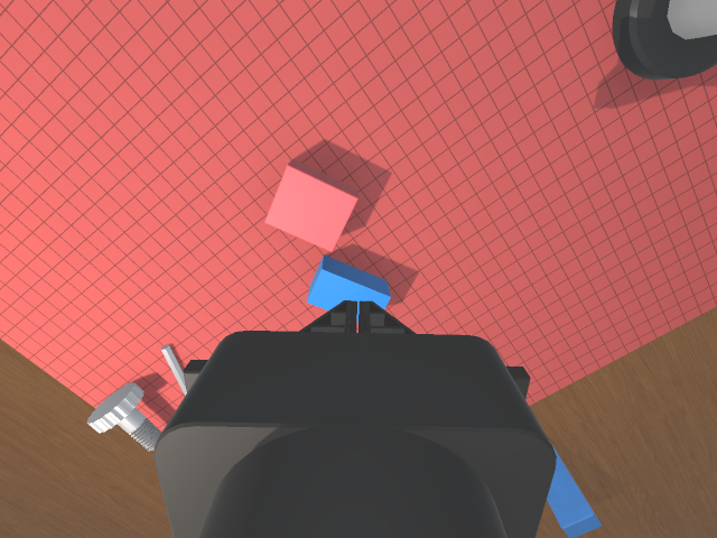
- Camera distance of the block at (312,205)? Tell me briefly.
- 27.6 centimetres or so.
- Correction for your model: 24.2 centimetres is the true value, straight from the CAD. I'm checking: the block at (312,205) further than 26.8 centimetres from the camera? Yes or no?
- No
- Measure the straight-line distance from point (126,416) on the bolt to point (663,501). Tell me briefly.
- 214.4 centimetres
